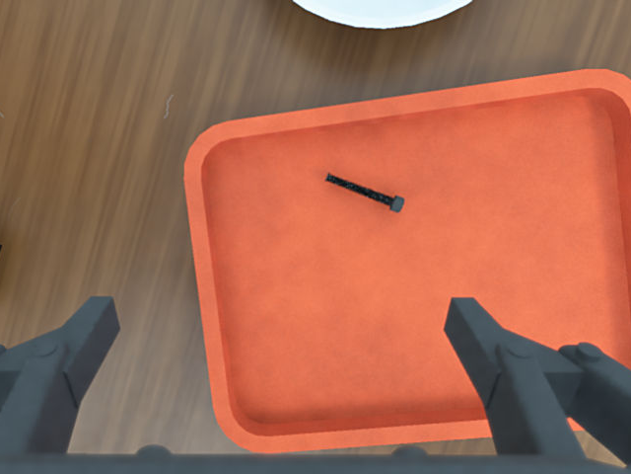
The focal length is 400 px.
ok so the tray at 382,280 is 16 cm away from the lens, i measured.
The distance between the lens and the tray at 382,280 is 16 cm.
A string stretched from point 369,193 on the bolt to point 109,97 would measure 11 cm.
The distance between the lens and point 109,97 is 16 cm.
